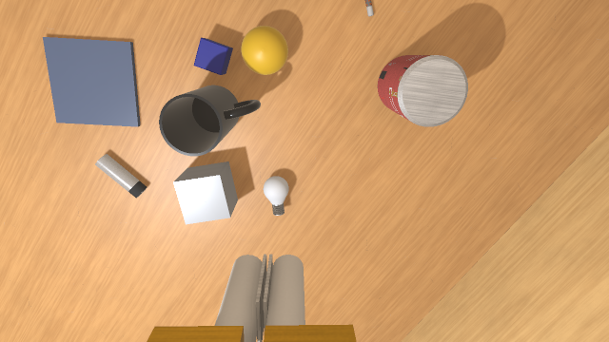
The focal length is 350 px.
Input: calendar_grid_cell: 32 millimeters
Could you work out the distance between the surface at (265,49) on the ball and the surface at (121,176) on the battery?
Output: 266 millimeters
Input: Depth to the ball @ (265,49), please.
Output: 403 millimeters
